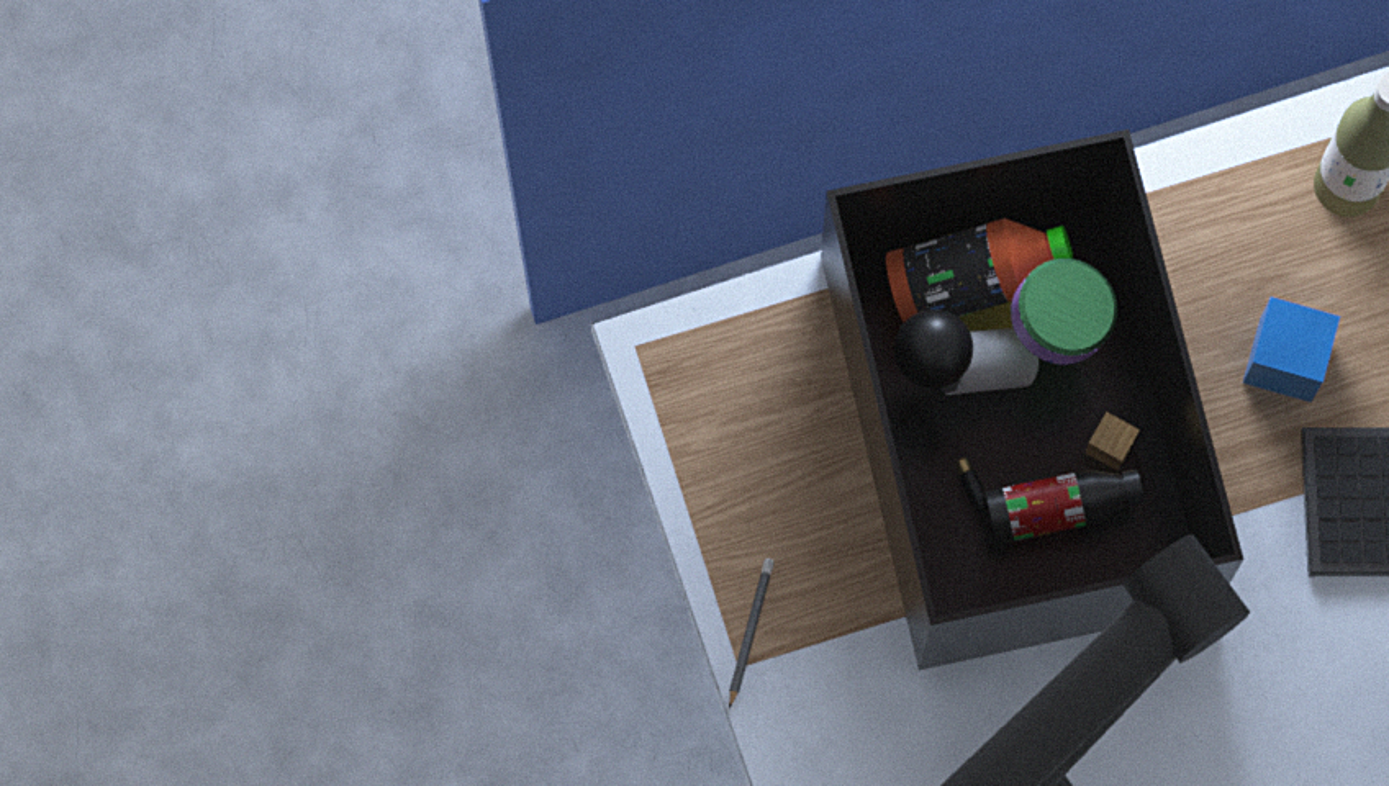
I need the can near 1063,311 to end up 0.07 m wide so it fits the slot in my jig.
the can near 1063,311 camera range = 2.9 m
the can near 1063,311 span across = 0.09 m
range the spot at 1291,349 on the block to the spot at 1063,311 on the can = 0.21 m
